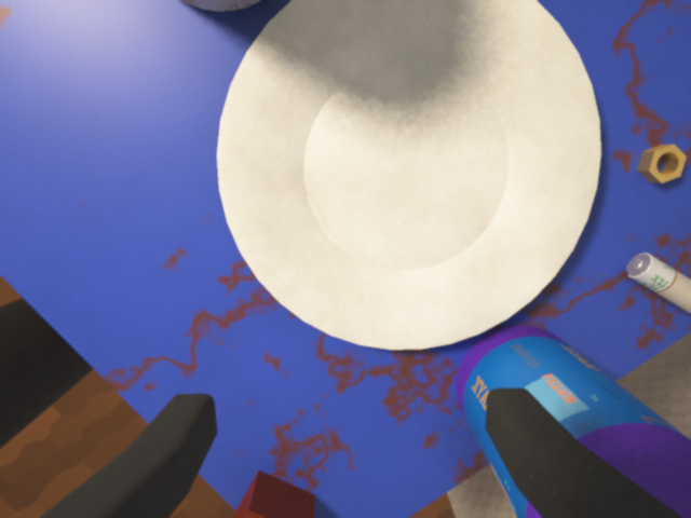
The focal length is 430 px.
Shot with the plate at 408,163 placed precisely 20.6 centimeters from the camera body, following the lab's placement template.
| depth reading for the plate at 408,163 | 20.6 centimeters. |
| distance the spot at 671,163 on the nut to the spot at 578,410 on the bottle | 13.8 centimeters. |
